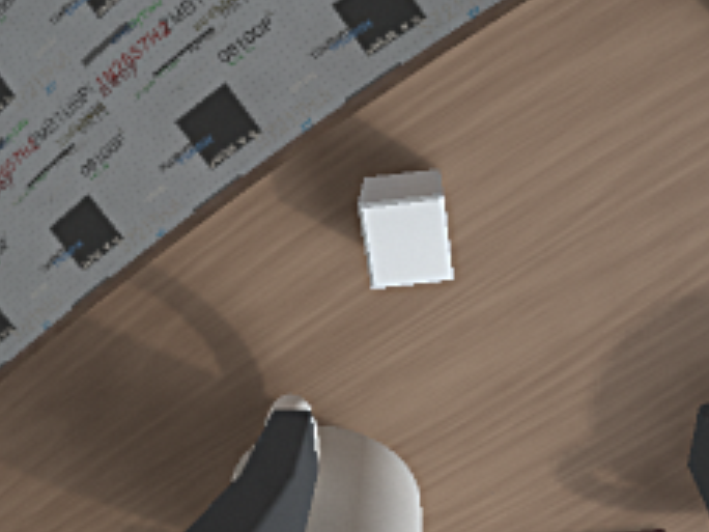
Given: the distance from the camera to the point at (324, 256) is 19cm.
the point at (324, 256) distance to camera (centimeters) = 19
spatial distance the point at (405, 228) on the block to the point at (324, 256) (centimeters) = 3
